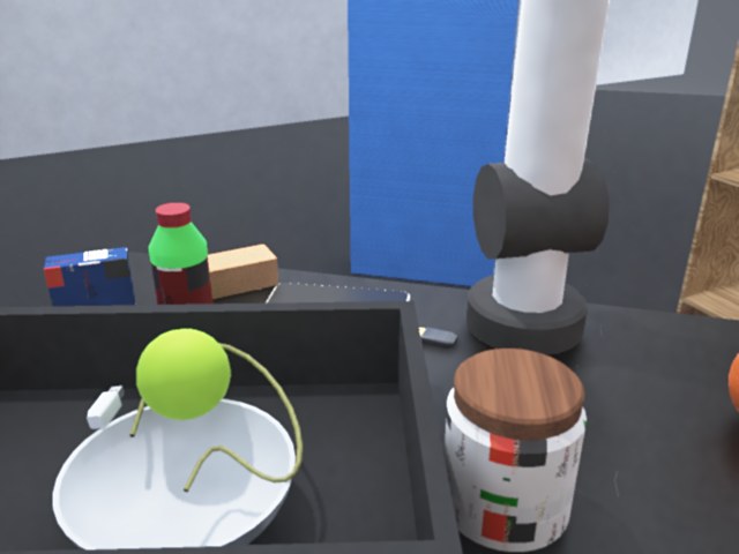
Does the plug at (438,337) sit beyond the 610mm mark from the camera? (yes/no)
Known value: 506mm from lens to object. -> no
